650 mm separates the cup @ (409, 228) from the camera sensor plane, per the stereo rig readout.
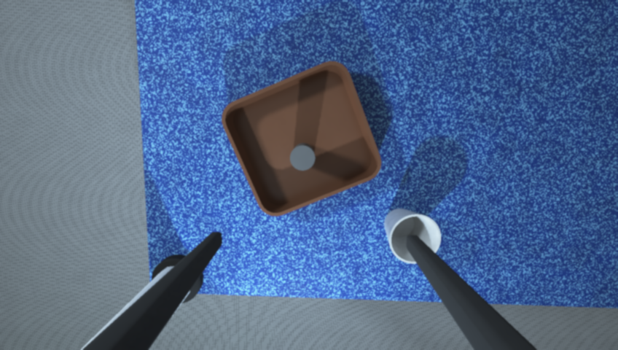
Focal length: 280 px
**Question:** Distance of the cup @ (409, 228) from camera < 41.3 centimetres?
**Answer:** no

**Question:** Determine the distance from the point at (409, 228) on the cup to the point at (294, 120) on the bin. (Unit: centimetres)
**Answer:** 35.8

